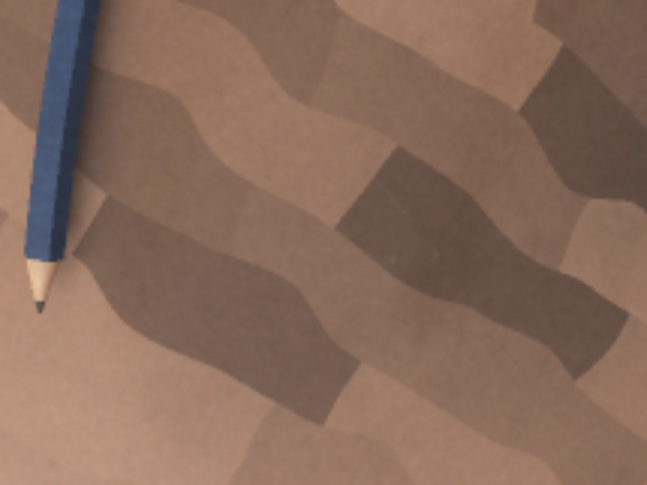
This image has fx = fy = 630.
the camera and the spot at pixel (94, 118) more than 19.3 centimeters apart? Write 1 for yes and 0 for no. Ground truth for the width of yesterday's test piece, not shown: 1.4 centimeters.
0.
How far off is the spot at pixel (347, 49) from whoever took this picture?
Looks like 13.8 centimeters.
